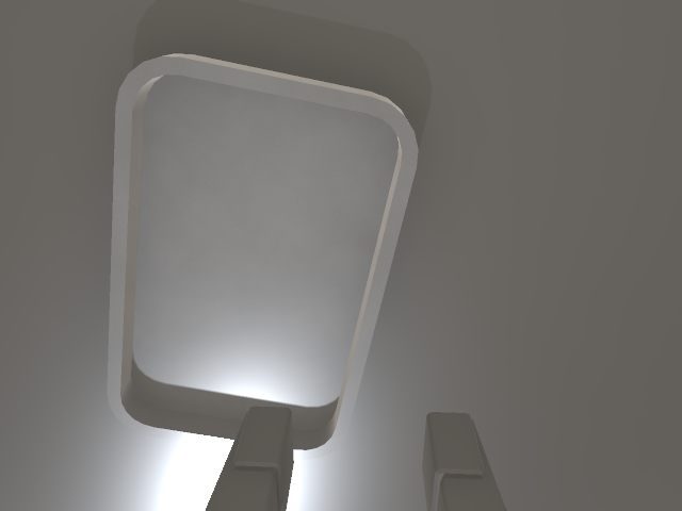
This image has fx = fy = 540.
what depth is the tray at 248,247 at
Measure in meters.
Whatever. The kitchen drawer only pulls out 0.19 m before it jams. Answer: 0.28 m.
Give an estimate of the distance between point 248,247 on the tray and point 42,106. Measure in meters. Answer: 0.12 m.
